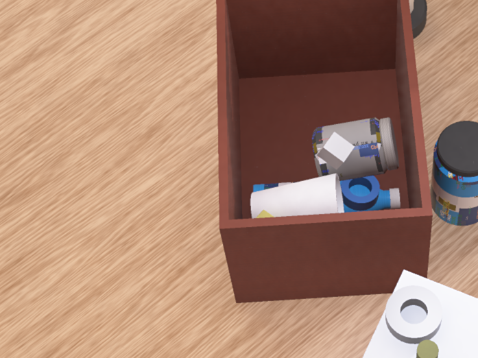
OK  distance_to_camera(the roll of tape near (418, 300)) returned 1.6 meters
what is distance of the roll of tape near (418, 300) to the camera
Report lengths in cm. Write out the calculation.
Depth ~ 160.0 cm (as stated)
There's nothing to calculate: the depth is 160.0 cm.
